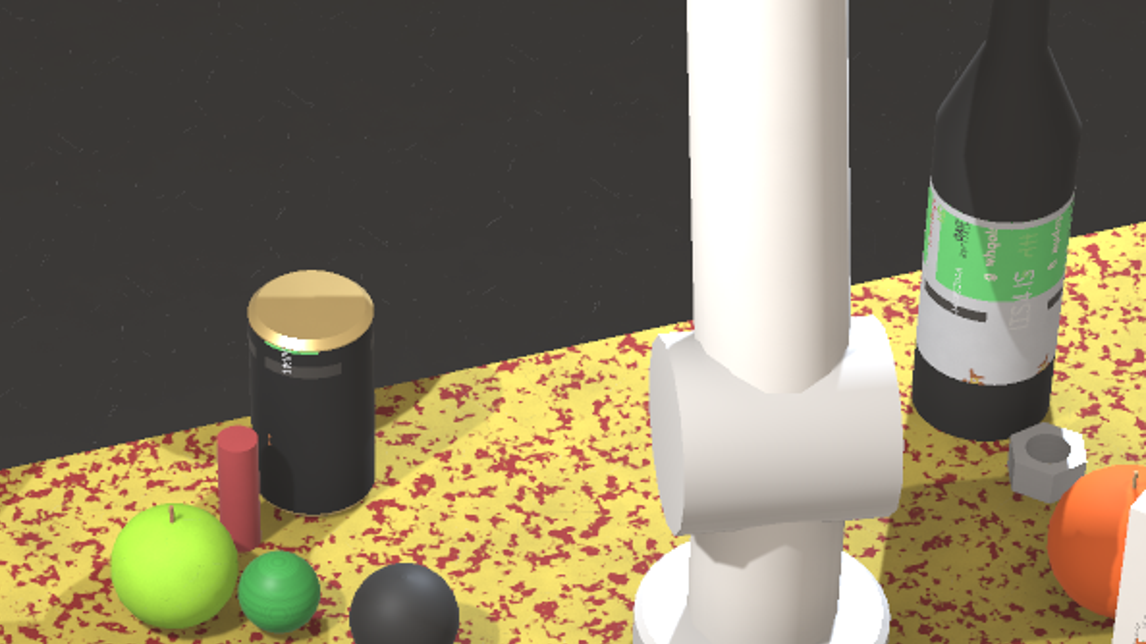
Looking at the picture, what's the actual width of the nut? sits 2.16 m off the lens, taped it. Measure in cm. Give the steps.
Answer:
Depth = 216.0 cm (your figure)
Endpoints: (1008, 462), (1085, 462)
Size in the image = 1085 - 1008 = 77 px
Focal length ≈ 4630 px
Actual size = depth * size in the image / focal length = 216.0 * 77 / 4630 = 3.6 cm
